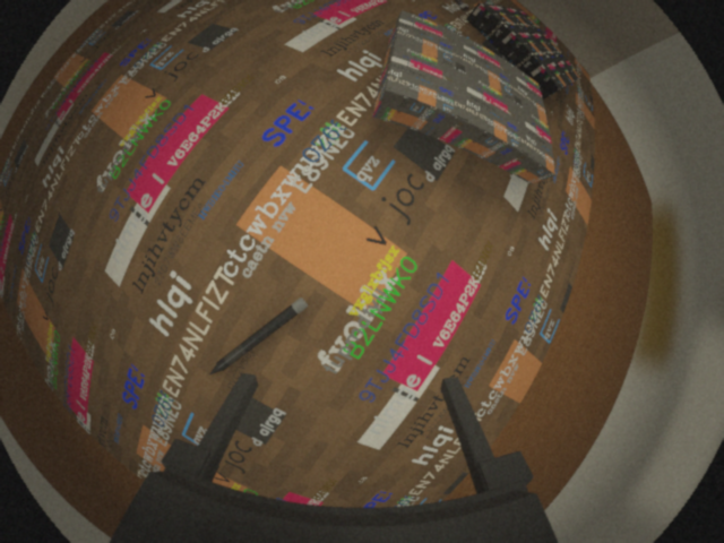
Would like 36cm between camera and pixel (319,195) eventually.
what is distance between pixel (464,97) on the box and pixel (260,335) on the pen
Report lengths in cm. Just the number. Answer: 27.5
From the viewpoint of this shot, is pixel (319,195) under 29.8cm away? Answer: Yep.
